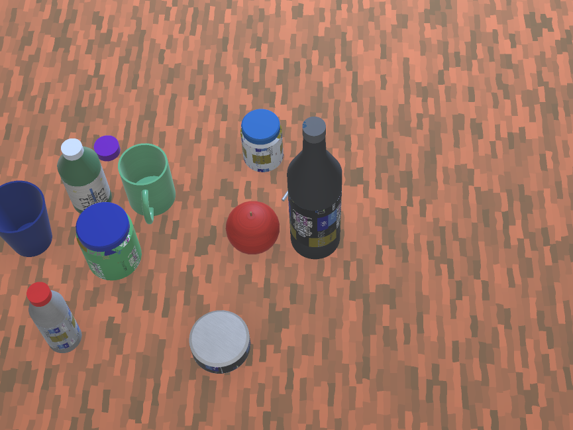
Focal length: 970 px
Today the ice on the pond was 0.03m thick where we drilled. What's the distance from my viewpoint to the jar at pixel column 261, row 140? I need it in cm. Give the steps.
Physical span ≈ 10.2 cm
Endpoints: (259, 109), (263, 171)
Apparent span = √((263 − 259)² + (171 − 109)²) = 62 px
Distance = focal length × physical span ÷ apparent span = 970 × 10.2 ÷ 62 = 159.6 cm
